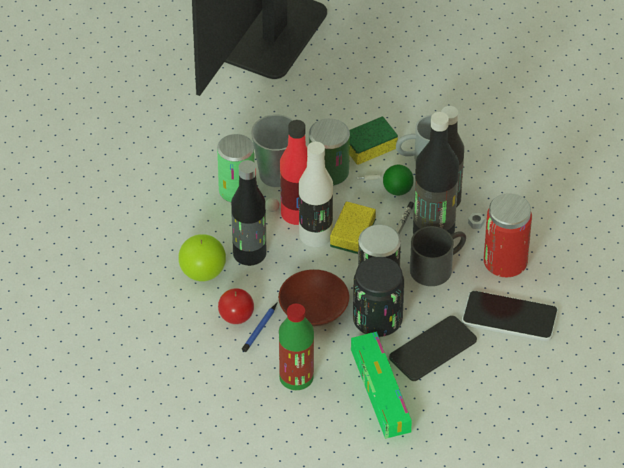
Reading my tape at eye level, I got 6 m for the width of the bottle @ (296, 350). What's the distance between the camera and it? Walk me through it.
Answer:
6 m can't be right, so I'll go by the picture.
Physical size ~ 5.8 cm
Edges: (279, 347), (313, 347)
Apparent size = 313 - 279 = 34 px
Focal length ~ 2700 px
Depth = focal length * physical size / apparent size = 2700 * 5.8 / 34 = 460.6 cm
